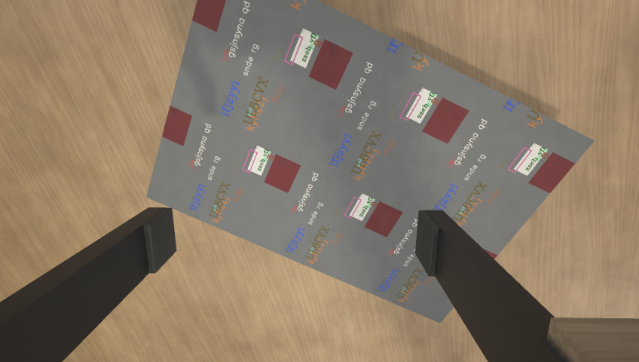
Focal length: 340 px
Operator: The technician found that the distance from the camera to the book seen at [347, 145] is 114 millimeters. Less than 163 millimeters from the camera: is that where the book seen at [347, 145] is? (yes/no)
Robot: Yes.
